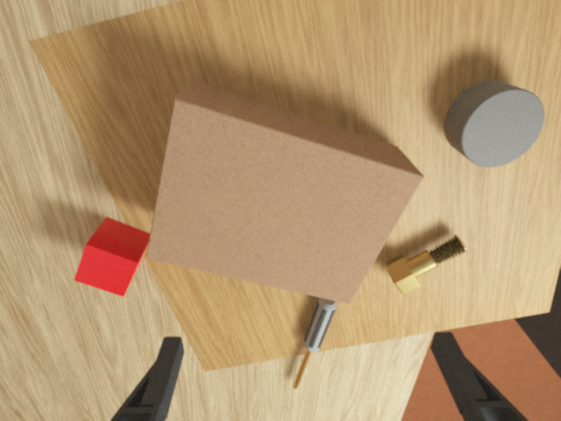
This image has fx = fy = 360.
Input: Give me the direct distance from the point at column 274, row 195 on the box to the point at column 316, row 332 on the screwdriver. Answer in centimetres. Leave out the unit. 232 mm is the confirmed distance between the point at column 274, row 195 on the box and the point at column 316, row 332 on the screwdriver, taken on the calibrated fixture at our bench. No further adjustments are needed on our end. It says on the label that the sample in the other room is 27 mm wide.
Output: 23.2
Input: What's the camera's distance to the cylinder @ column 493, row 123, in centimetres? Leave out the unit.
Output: 30.2
